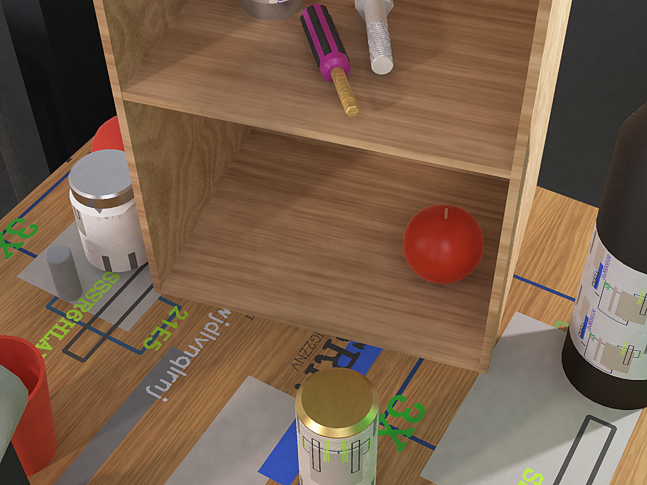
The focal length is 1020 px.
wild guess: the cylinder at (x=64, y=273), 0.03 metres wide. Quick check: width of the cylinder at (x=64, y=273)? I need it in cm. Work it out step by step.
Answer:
Depth ≈ 84.7 cm
Edge pixels: (52, 277), (76, 269)
Apparent size = √((76 - 52)² + (277 - 269)²) = 25 px
Actual size = depth × apparent size / focal length = 84.7 × 25 / 1020 = 2.1 cm
